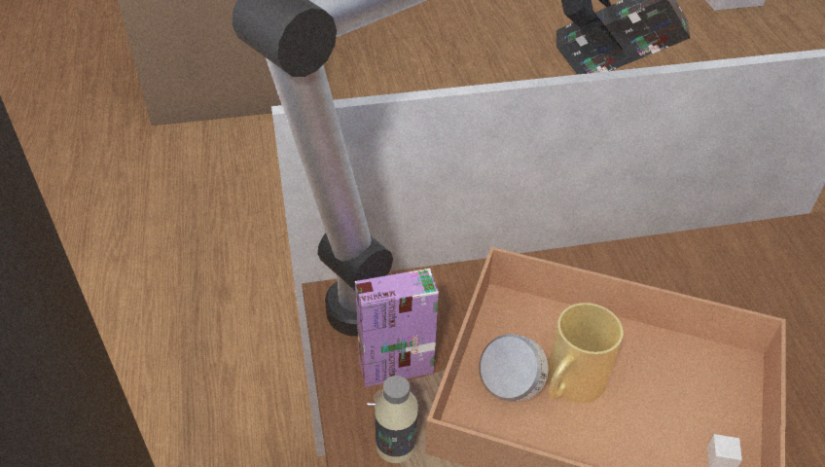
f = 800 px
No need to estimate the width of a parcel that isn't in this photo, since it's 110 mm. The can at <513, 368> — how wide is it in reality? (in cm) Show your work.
Depth ≈ 102.2 cm
Opposite edges: (479, 367), (548, 367)
Size in pixels = 548 − 479 = 69 px
True size = depth × size in pixels ÷ focal length = 102.2 × 69 ÷ 800 = 8.8 cm
